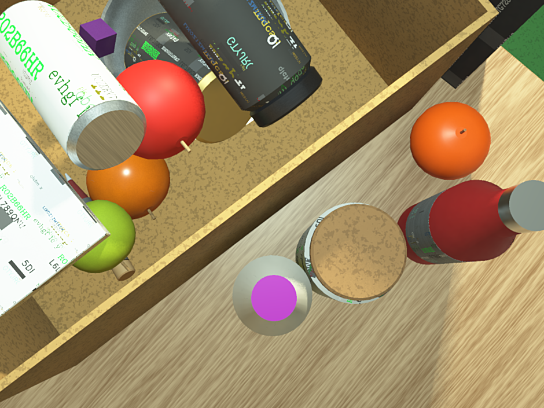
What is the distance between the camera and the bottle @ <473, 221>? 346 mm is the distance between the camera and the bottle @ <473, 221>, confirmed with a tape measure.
346 mm.

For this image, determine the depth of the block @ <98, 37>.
433 mm.

